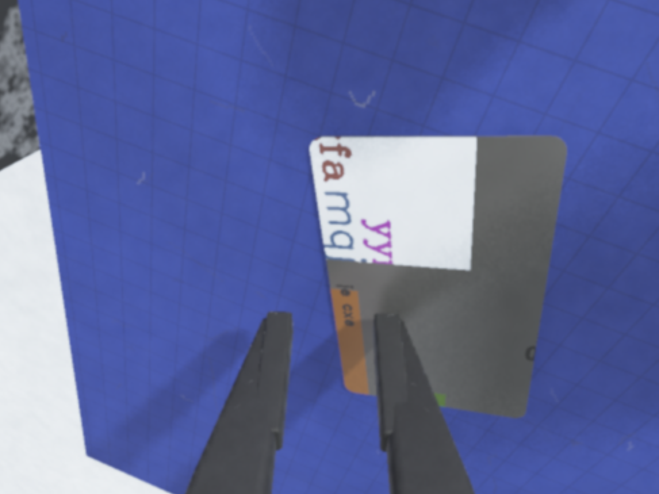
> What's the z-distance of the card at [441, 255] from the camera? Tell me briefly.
4.7 inches.
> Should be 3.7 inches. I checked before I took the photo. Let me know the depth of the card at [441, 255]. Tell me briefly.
3.7 inches, going by the figure you gave.
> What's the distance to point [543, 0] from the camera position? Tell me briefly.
The depth is 2.6 inches.
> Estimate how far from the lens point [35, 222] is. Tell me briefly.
That's 41.6 inches.
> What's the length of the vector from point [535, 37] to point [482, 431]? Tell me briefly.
Straight line: 3.6 inches.
